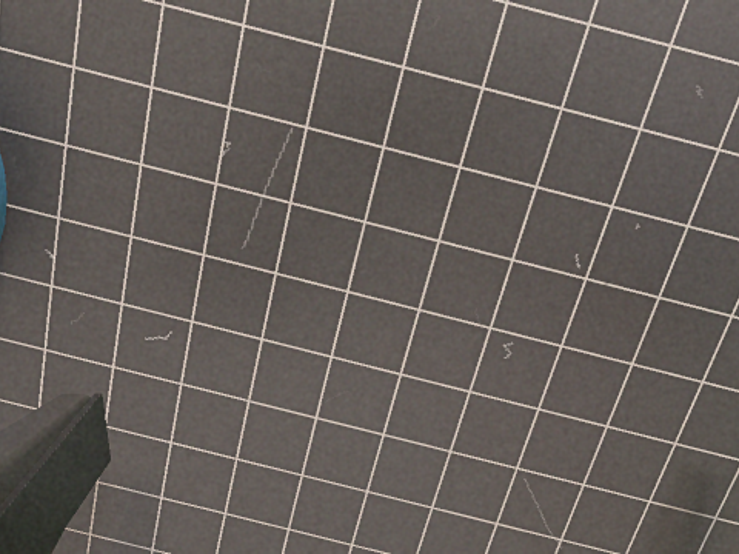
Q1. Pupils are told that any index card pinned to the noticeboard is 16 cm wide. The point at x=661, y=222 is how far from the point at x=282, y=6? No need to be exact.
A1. About 7 cm.

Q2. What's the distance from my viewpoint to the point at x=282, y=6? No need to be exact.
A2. About 11 cm.

